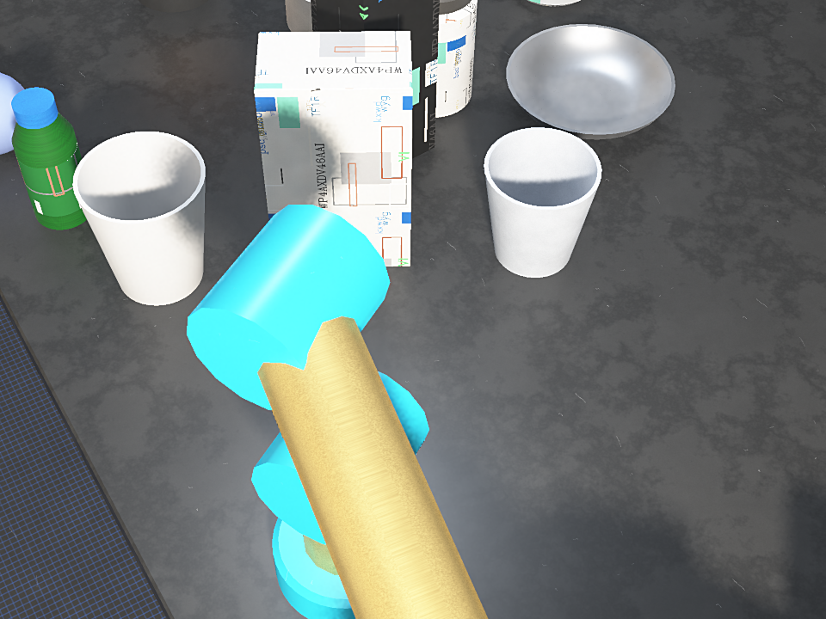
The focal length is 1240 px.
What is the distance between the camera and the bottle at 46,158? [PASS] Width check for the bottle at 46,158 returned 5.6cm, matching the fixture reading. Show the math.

Physical size ≈ 5.6 cm (your figure)
Edges: (20, 167), (78, 149)
Size in pixels = sqrt((78 - 20)^2 + (167 - 149)^2) = 61 px
Depth = focal length * physical size / size in pixels = 1240 * 5.6 / 61 = 113.8 cm
